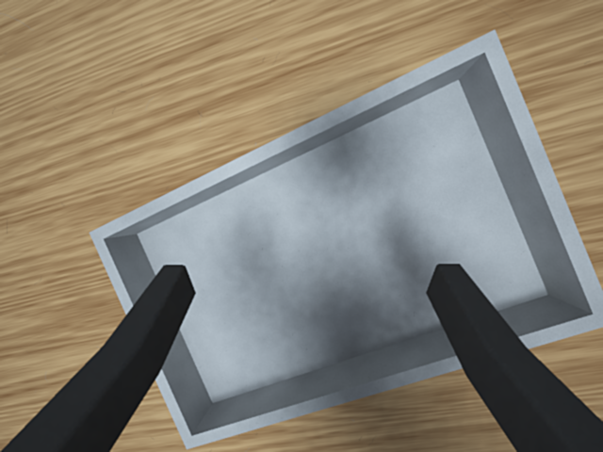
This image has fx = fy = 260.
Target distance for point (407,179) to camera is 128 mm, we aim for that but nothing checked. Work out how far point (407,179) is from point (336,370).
126 mm
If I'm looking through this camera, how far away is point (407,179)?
154 mm
